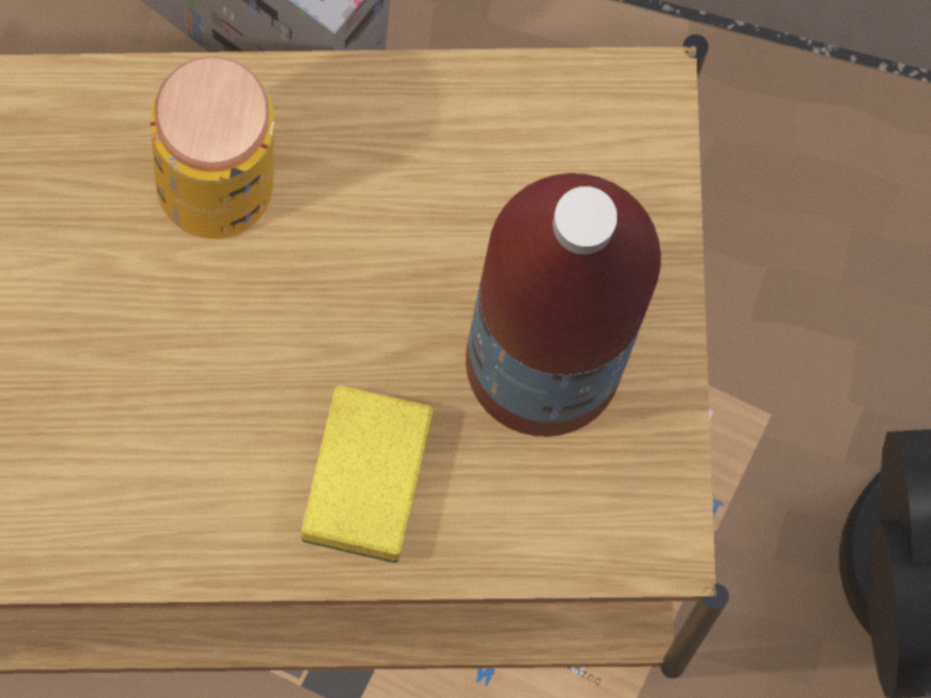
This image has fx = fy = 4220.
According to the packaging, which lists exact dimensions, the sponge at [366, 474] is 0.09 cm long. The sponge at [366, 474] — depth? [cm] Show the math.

0.09 cm can't be right, so I'll go by the picture.
True size ≈ 8.9 cm
Opposite edges: (348, 552), (384, 396)
Apparent size = √((384 - 348)² + (552 - 396)²) = 160 px
Depth = focal length · true size / apparent size = 4220 · 8.9 / 160 = 234.7 cm
